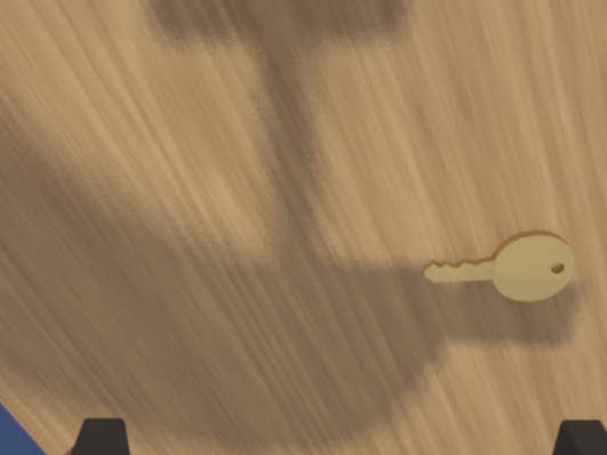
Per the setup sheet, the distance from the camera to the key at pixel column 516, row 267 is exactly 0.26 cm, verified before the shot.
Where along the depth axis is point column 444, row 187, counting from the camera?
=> I'd estimate 18.7 cm.
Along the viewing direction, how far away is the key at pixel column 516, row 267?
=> That 0.26 cm doesn't fit this picture. I'd estimate 19.7 cm.
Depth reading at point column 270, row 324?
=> The camera is 21.6 cm from point column 270, row 324.
